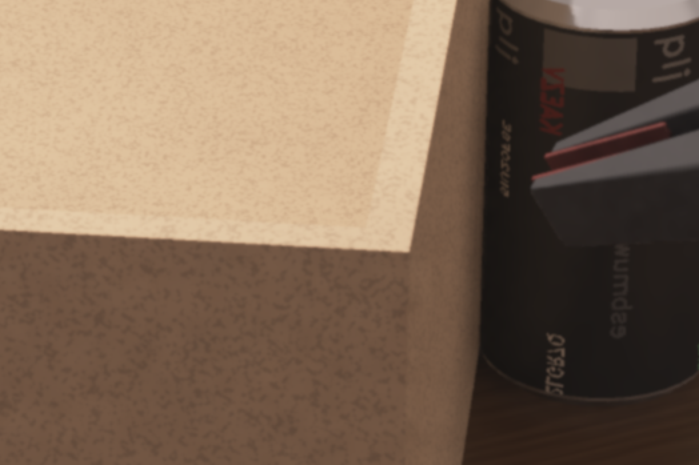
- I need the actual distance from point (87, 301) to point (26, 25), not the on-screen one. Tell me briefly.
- Around 498 mm, point to point.
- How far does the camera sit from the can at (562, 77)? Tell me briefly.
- Approximately 1155 mm.
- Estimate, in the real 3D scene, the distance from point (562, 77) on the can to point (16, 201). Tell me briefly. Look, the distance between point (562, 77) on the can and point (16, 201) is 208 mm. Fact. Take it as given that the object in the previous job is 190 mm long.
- Straight line: 208 mm.
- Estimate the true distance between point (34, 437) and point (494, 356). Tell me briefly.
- 269 mm
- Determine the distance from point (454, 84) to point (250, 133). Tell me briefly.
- Straight line: 291 mm.
